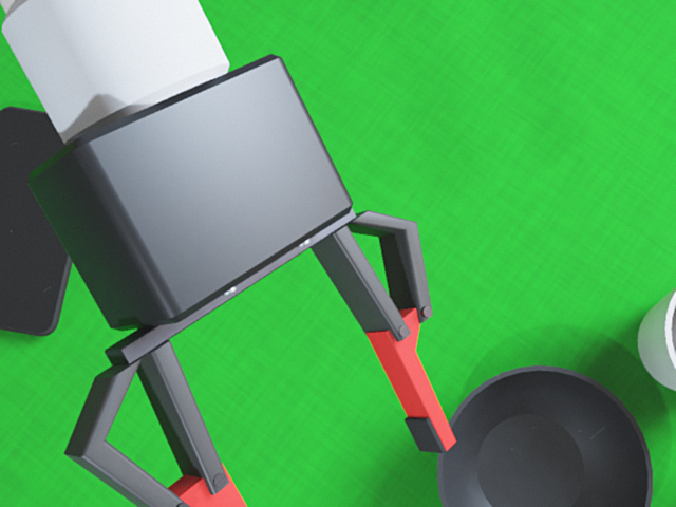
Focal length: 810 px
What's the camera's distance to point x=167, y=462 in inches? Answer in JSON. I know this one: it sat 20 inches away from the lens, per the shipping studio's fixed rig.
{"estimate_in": 20}
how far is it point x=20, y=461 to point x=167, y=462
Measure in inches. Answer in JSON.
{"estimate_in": 3.6}
